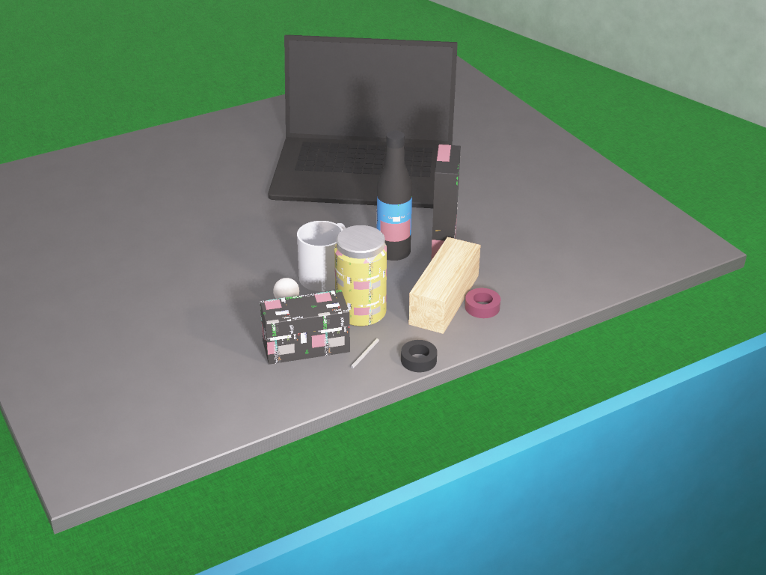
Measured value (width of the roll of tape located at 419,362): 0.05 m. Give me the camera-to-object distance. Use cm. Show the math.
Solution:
Physical size = 5.0 cm (from the question)
Edges: (401, 356), (436, 356)
Size in the image = 436 − 401 = 35 px
Focal length ≈ 1110 px
Depth = focal length × physical size ÷ size in the image = 1110 × 5.0 ÷ 35 = 158.6 cm
